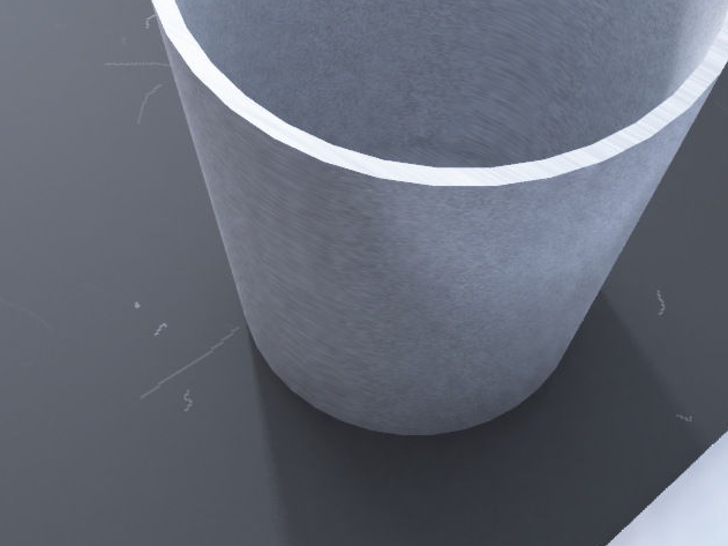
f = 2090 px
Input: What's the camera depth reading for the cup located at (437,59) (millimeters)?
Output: 384 mm.
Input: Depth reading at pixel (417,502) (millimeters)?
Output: 367 mm.
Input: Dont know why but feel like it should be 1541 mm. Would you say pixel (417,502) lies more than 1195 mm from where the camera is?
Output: No.
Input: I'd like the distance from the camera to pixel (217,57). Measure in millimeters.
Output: 345 mm.
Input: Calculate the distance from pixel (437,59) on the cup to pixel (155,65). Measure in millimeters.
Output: 64 mm.
